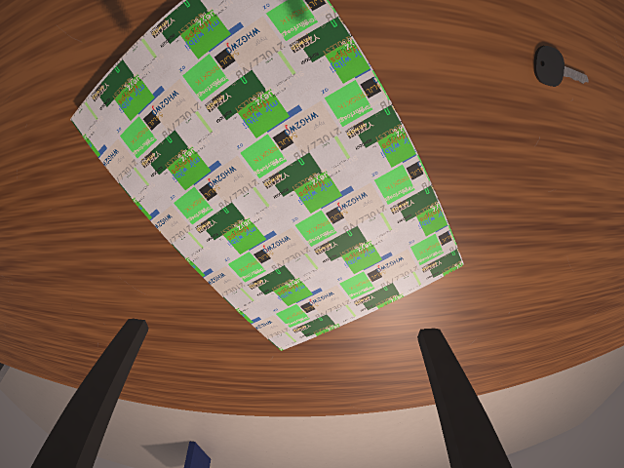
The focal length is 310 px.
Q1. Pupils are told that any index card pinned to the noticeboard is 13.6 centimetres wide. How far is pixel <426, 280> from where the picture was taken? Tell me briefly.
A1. Roughly 21.9 centimetres from the viewpoint.

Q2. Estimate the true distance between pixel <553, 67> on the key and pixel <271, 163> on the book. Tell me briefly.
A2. I'd say 20.3 centimetres.

